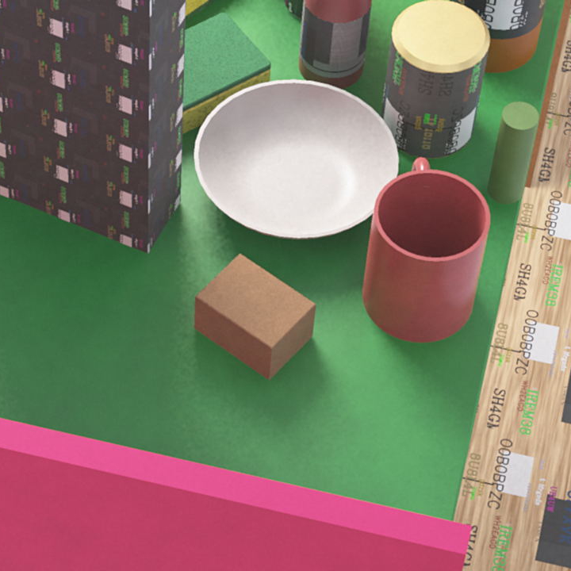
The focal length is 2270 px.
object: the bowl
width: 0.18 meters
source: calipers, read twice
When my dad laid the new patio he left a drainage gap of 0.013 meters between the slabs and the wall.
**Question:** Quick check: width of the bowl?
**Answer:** 0.18 meters

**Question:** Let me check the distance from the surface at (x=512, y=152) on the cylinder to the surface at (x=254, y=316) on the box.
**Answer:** 0.28 meters

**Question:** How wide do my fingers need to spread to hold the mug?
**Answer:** 0.09 meters

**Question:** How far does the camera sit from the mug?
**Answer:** 1.96 meters

